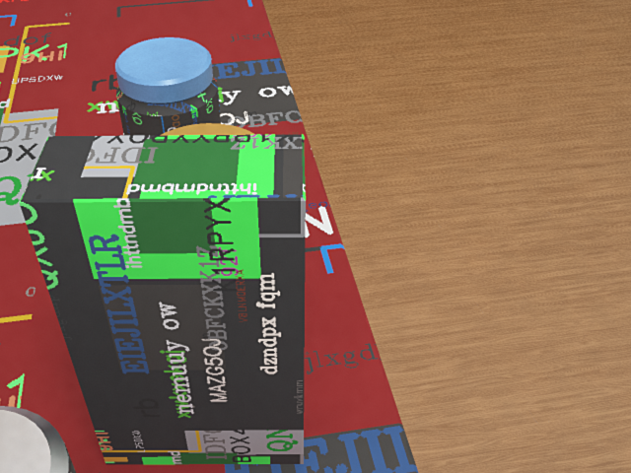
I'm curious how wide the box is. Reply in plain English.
9.5 cm, roughly.
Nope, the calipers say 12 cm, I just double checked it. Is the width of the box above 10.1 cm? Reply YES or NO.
YES
